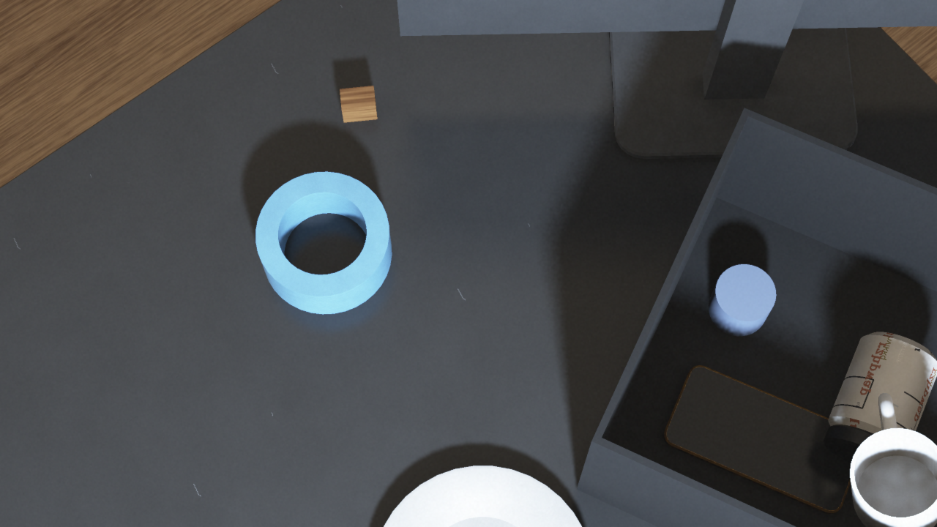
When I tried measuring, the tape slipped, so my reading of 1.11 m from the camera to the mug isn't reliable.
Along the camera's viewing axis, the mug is 1.22 m out.
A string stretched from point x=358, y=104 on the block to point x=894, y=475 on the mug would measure 0.56 m.
